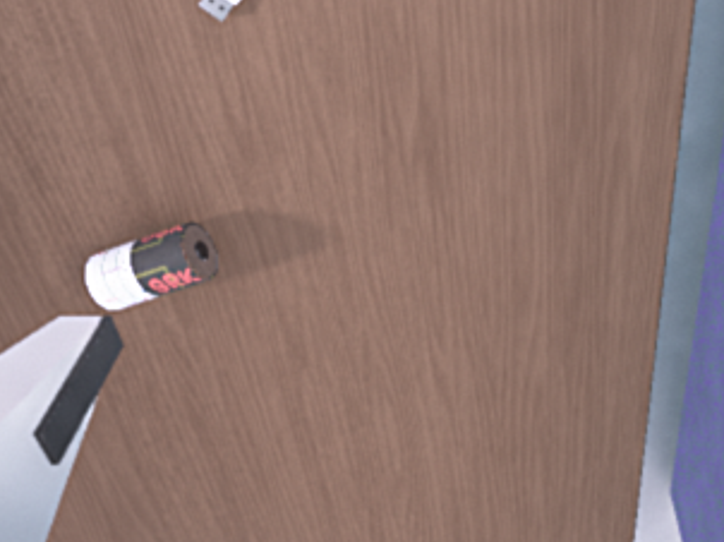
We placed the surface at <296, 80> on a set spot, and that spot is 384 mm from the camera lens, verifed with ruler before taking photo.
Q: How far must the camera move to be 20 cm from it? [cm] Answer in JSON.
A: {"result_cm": 18.4}
